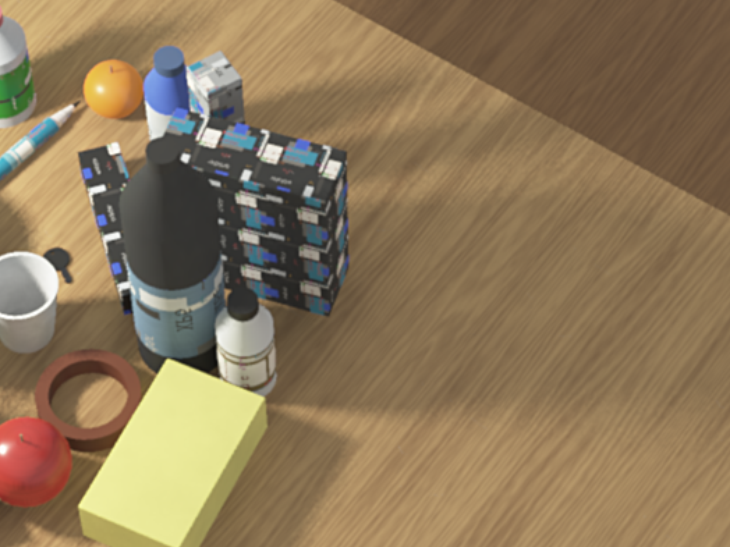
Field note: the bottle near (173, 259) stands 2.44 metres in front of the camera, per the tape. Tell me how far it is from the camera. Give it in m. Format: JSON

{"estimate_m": 2.44}

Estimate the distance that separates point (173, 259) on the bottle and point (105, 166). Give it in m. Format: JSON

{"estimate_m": 0.3}

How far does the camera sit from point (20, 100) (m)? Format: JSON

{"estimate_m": 2.76}

